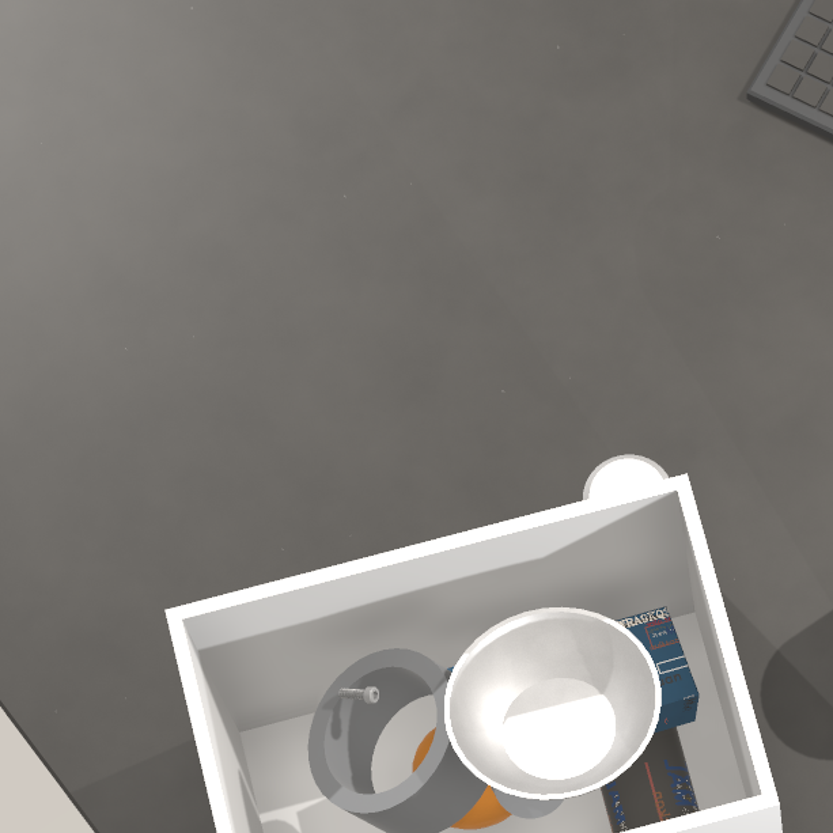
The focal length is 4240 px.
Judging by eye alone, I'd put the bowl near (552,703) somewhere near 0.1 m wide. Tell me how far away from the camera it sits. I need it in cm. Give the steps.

True size ≈ 12.0 cm
Opposite edges: (445, 703), (659, 703)
Size in the image = 659 − 445 = 214 px
Depth = focal length × true size / size in the image = 4240 × 12.0 / 214 = 237.8 cm
